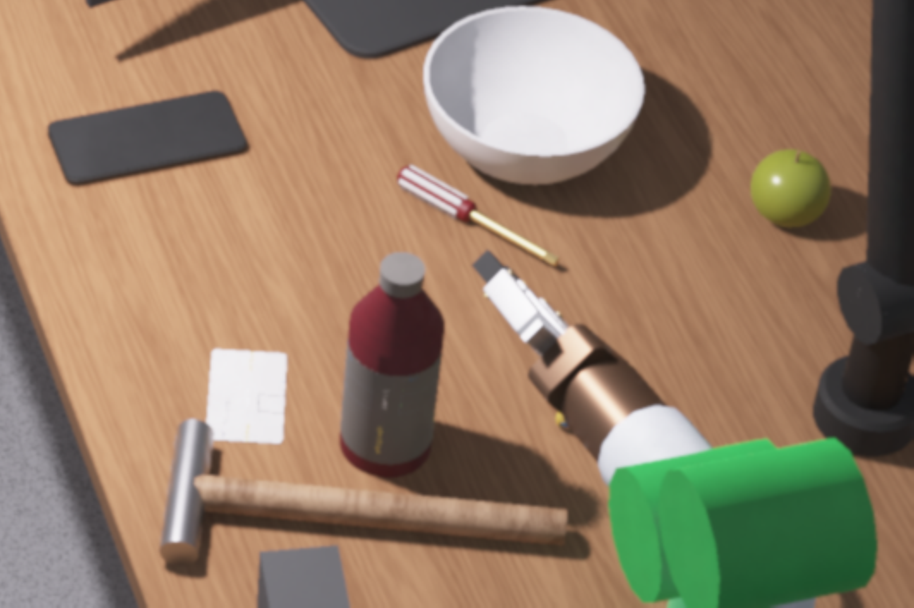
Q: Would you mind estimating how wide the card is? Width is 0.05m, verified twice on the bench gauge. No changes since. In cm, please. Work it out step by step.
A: True span = 5.0 cm, as given
So the width is 5.0 cm.
